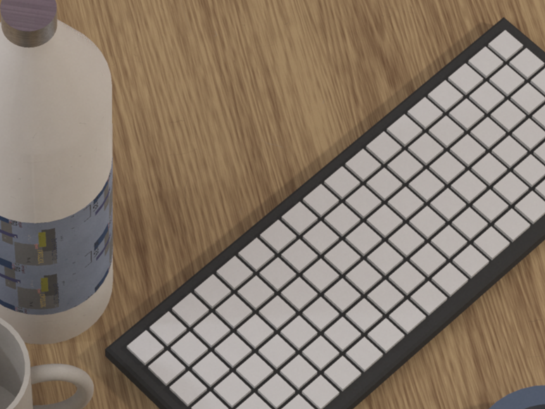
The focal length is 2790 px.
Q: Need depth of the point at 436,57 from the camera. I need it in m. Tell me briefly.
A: Depth: 1.84 metres.
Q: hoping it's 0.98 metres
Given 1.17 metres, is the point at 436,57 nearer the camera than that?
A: No.
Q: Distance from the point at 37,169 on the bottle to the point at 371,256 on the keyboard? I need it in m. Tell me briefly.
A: Around 0.29 metres.
